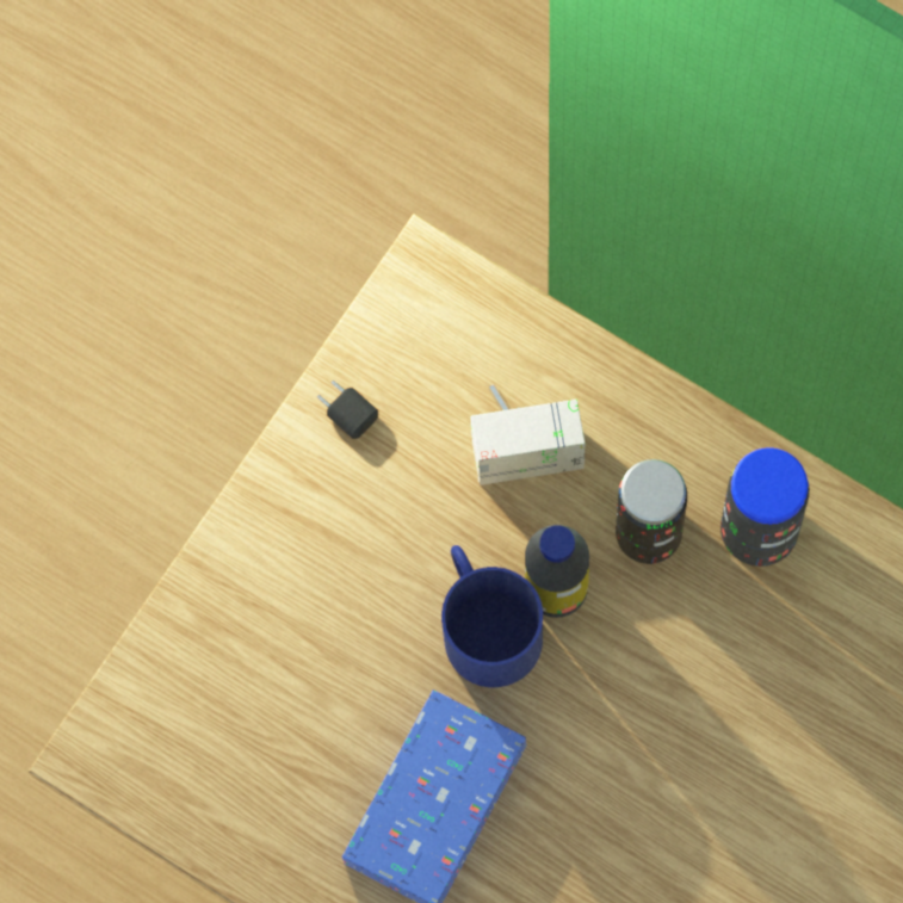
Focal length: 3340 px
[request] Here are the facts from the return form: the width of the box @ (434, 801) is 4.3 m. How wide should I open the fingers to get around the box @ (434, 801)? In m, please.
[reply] It looks closer to 0.1 m, so I'd double-check that 4.3 m.
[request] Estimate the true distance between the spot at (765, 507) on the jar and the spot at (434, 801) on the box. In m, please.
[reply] Roughly 0.39 m
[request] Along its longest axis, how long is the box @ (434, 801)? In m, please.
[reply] Roughly 0.17 m
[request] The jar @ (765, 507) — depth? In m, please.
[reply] Roughly 2.89 m
